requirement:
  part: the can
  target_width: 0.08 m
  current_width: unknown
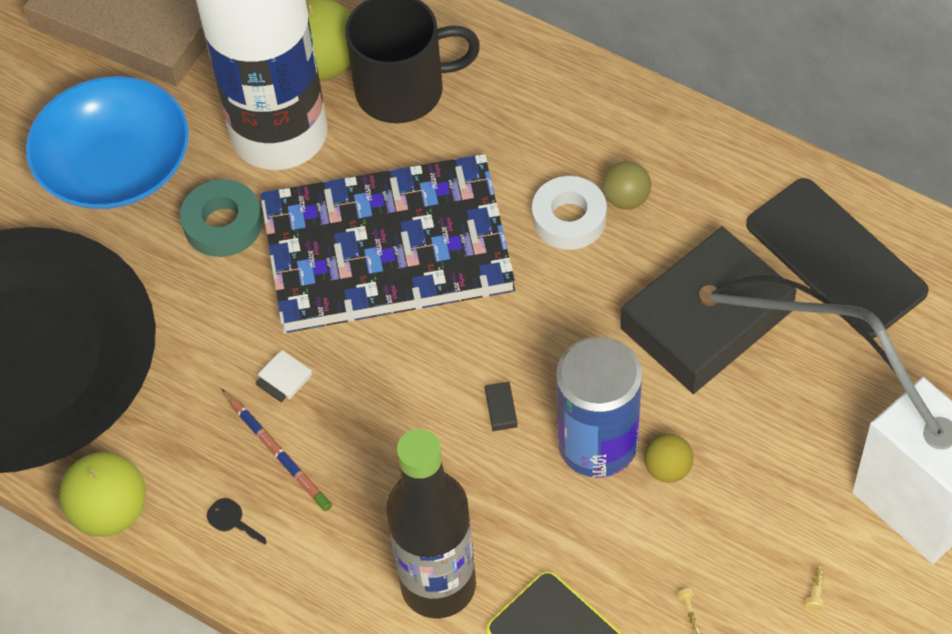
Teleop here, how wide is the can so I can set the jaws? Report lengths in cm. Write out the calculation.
Depth ~ 156.9 cm
Edge pixels: (557, 407), (639, 407)
Apparent span = 639 - 557 = 82 px
Focal length ~ 2030 px
Actual span = depth * apparent span / focal length = 156.9 * 82 / 2030 = 6.3 cm
